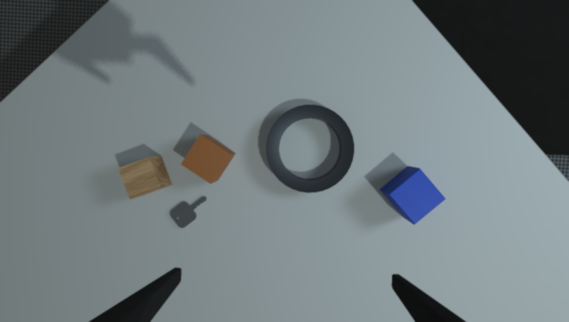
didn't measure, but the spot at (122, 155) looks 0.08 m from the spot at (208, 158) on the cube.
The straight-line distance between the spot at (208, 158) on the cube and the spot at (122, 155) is 0.128 m.
